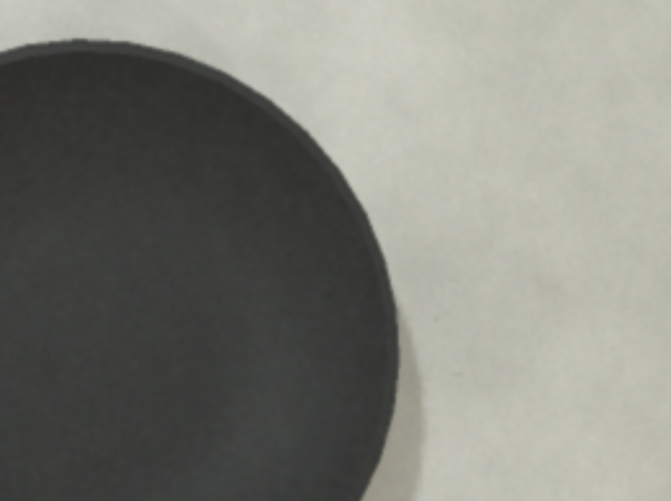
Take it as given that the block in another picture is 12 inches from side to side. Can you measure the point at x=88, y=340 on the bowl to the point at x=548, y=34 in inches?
6.2 inches.
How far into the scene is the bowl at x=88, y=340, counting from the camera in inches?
10.7 inches.
